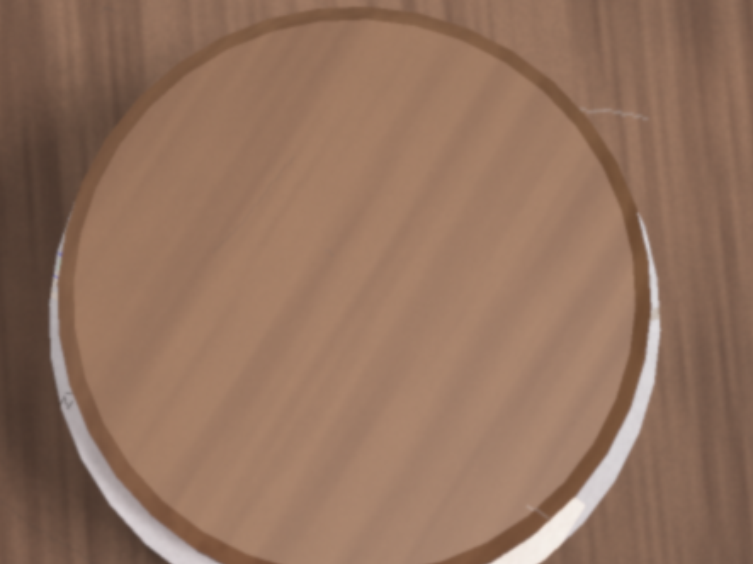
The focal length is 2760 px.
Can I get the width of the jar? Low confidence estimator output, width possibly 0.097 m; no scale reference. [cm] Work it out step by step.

Distance from the camera ≈ 30.9 cm
Opposite edges: (137, 100), (569, 533)
Size in pixels = √((569 - 137)² + (533 - 100)²) = 612 px
Physical size = distance from the camera · size in pixels / focal length = 30.9 · 612 / 2760 = 6.9 cm
